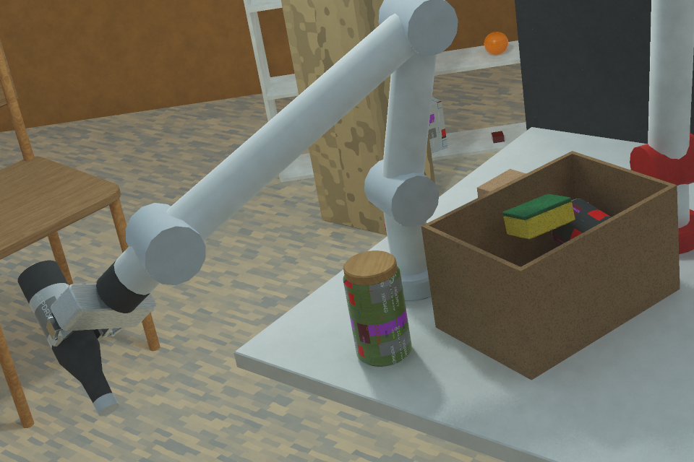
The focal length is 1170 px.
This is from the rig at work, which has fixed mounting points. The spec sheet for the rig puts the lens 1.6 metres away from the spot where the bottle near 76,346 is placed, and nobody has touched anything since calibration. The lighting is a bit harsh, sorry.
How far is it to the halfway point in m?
0.8
